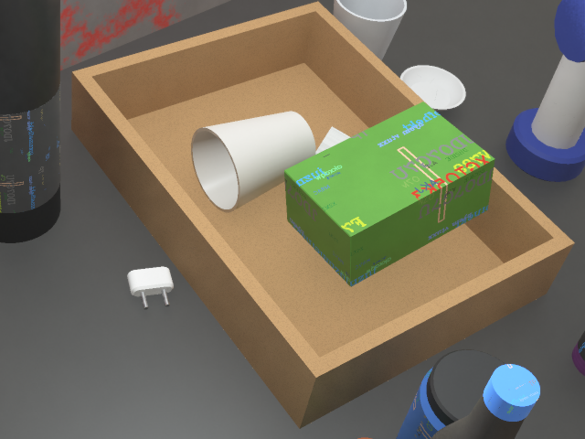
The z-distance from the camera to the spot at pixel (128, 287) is 0.895 meters.
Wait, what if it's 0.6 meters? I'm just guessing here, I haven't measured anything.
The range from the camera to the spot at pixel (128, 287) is 0.895 meters.
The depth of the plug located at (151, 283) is 0.885 meters.
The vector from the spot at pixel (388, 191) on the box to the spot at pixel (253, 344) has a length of 0.174 meters.
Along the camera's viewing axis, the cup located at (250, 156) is 0.925 meters out.
